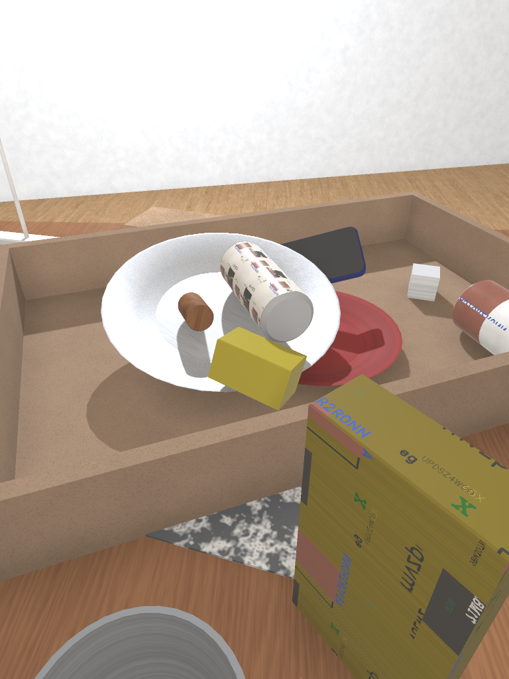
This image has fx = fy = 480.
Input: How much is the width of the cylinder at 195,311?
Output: around 2.6 centimetres
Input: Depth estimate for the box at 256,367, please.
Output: around 38.2 centimetres
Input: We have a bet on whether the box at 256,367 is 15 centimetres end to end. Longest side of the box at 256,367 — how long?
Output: around 7.6 centimetres
